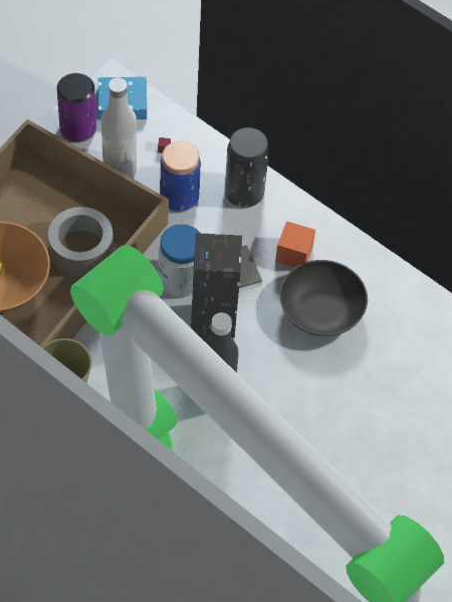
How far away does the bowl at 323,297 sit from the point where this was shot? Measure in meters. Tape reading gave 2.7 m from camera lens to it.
2.7 m.
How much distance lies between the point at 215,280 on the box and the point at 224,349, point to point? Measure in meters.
0.12 m.
